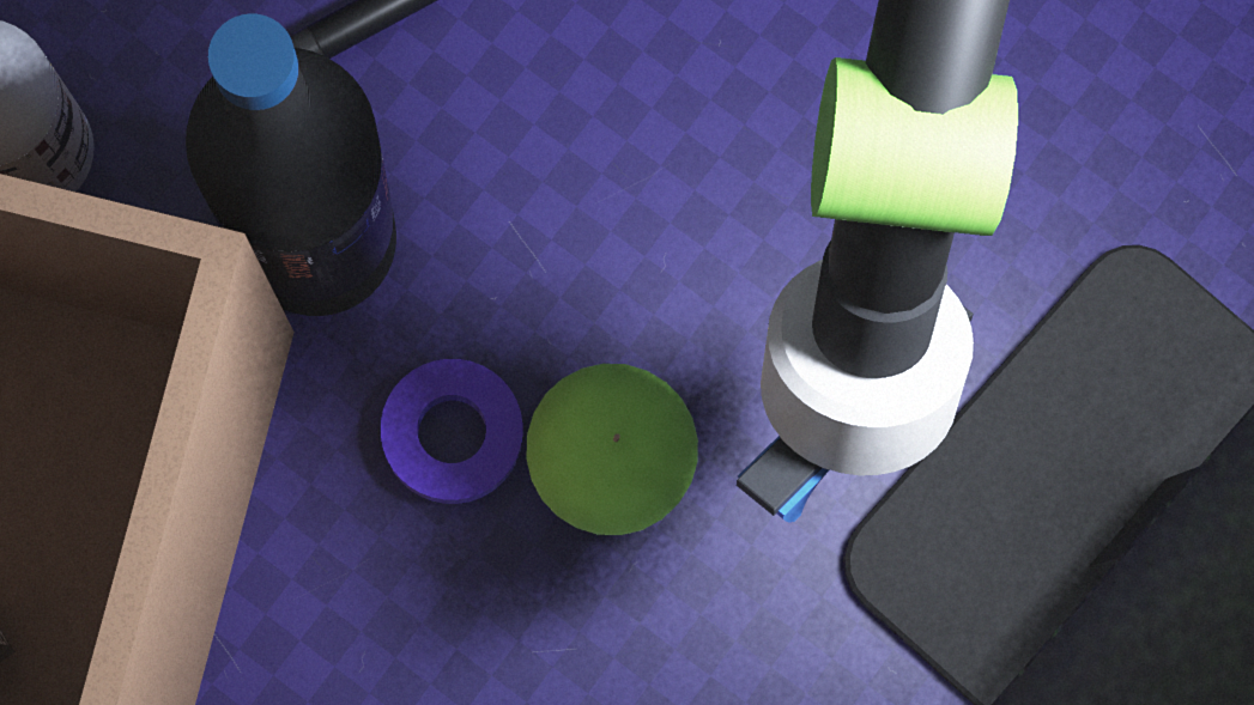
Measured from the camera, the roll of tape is 107 cm away.
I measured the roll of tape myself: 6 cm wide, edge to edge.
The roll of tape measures 6 cm across.
